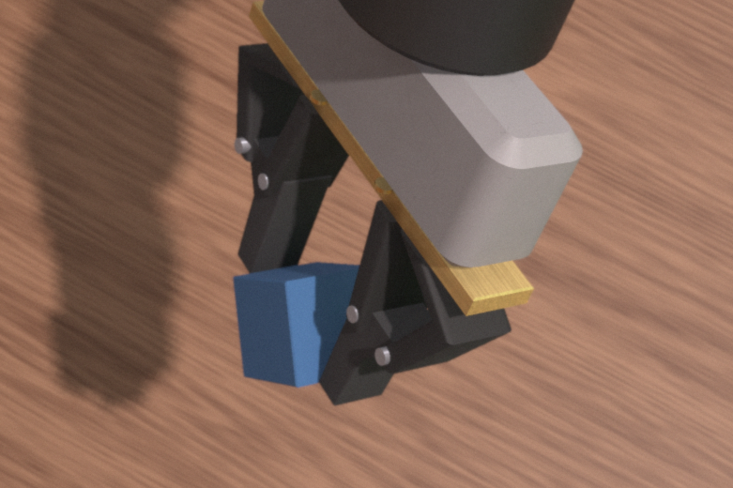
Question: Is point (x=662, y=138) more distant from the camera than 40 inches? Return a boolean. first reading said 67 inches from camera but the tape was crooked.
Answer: false

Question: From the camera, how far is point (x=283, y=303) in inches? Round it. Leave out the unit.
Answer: 17

